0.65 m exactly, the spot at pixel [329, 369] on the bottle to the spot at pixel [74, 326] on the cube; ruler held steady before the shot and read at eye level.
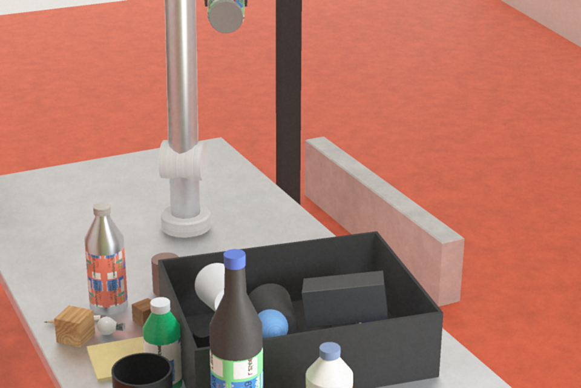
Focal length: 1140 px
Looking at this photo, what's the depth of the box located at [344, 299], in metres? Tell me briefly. Depth: 2.43 m.
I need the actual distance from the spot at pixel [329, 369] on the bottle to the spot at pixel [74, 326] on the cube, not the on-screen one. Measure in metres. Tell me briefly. Straight line: 0.65 m.
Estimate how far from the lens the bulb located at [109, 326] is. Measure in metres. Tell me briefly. The camera is 2.55 m from the bulb located at [109, 326].
